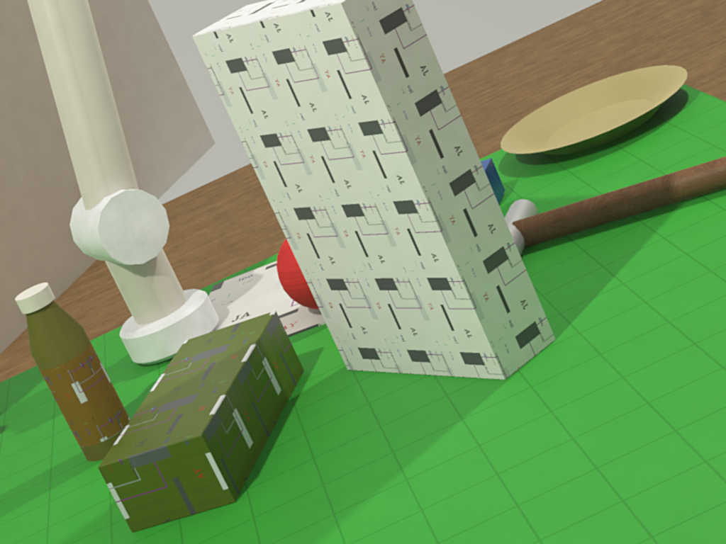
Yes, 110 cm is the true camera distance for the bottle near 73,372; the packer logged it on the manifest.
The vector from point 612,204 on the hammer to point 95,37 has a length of 39 cm.
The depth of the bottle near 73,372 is 110 cm.
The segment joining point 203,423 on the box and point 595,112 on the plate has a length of 54 cm.
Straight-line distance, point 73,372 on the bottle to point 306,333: 17 cm.
